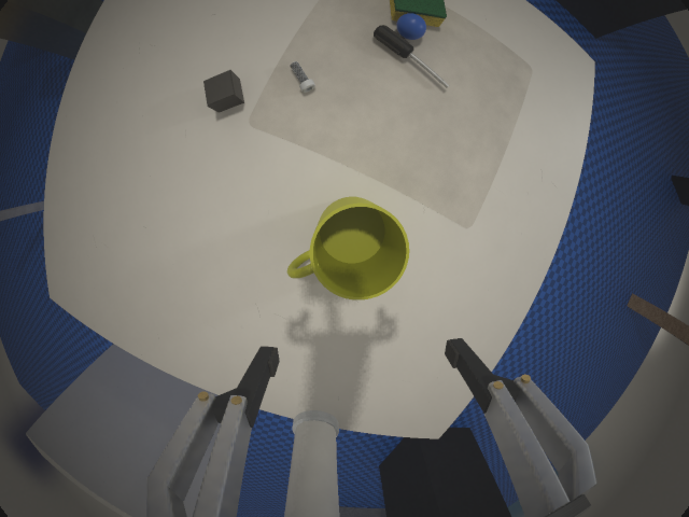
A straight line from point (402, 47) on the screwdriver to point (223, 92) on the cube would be 23 centimetres long.
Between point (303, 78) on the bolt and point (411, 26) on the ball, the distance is 16 centimetres.
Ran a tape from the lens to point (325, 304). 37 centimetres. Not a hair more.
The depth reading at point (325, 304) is 37 centimetres.
